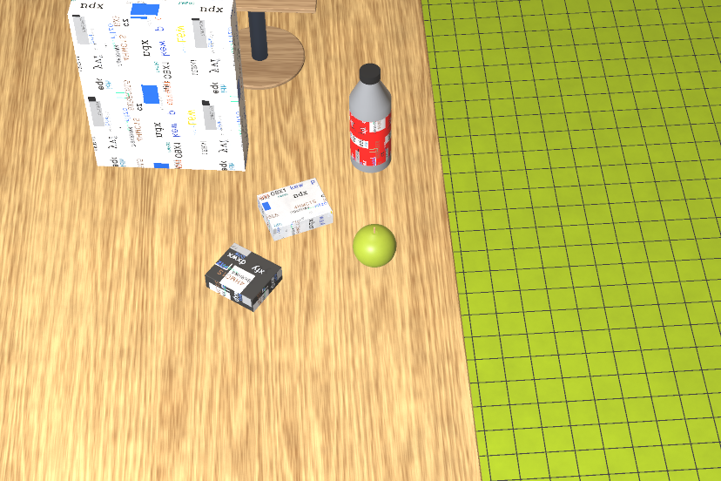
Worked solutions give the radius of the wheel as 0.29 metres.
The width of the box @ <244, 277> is 0.09 metres.
